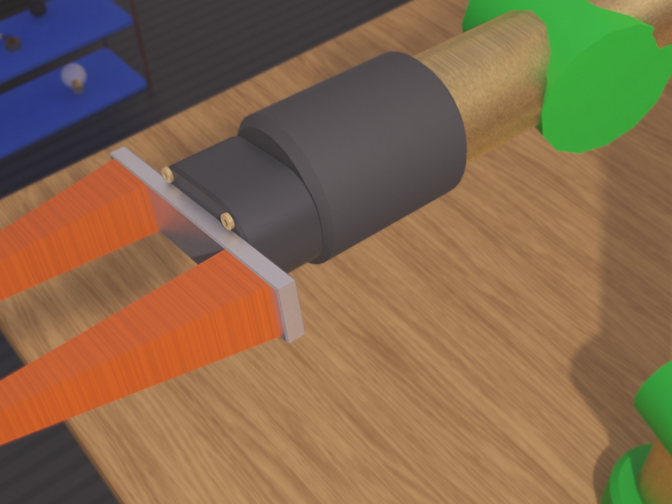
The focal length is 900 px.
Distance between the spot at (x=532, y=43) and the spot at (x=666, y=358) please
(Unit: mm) My estimate is 391 mm.
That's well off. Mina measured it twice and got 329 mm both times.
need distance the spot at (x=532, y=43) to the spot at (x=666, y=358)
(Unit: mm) That's given as 329 mm.
